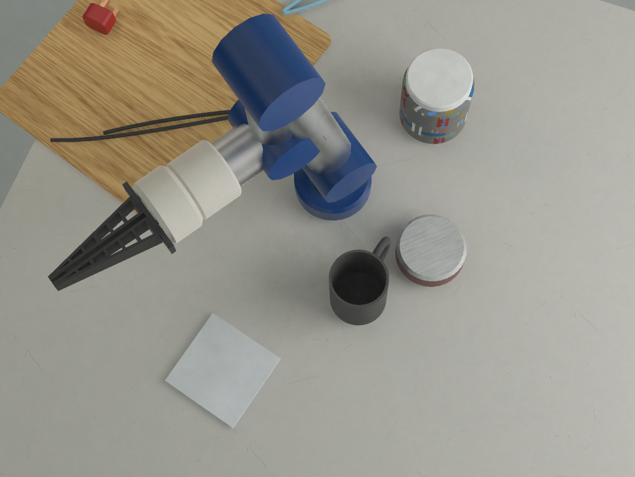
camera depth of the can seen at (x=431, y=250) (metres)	1.4
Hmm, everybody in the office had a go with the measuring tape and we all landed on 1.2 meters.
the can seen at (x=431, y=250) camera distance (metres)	1.2
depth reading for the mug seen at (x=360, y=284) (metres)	1.2
